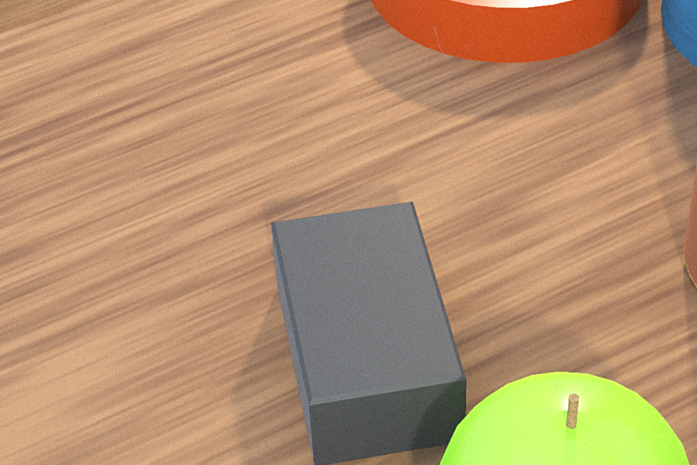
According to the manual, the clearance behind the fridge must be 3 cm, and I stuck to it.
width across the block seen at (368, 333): 4 cm
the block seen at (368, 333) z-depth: 45 cm
